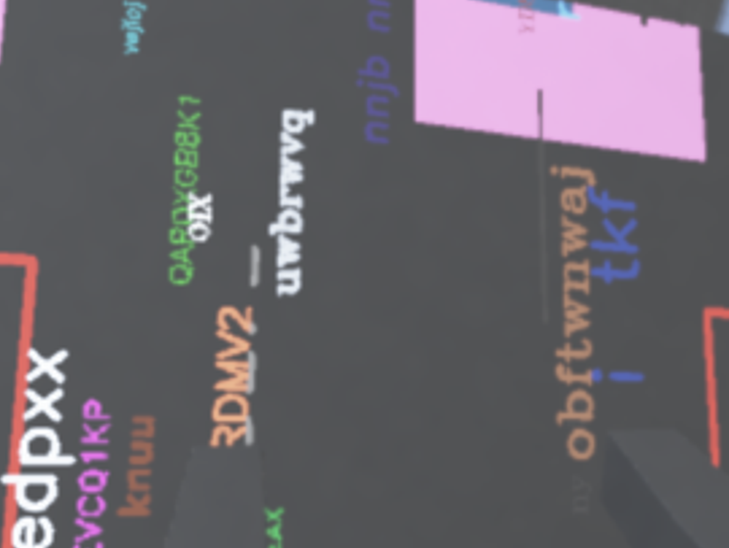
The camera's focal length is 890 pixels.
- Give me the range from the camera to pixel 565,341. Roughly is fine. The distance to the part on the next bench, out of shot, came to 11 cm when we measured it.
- About 20 cm.
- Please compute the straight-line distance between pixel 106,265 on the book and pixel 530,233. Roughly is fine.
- The distance is about 9 cm.
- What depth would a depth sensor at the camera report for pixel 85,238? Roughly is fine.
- I'd say 16 cm.
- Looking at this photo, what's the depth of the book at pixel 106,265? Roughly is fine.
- Its depth is about 16 cm.
